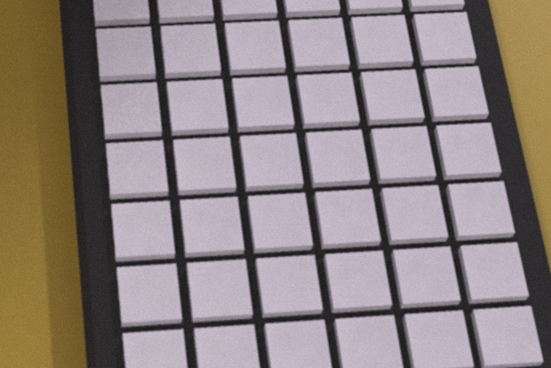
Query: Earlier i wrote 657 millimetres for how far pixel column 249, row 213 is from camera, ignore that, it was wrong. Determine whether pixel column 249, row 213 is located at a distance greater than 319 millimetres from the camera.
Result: Yes.
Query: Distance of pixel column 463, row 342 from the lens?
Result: Roughly 402 millimetres.
